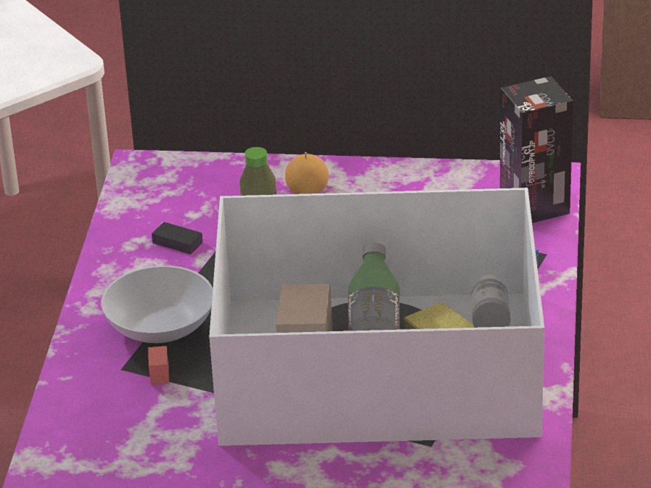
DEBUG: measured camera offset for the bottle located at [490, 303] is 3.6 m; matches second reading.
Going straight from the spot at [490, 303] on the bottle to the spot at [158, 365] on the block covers 0.54 m.
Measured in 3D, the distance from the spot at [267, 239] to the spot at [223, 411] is 0.38 m.
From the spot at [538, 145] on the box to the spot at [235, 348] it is 0.76 m.
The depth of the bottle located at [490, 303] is 3.6 m.
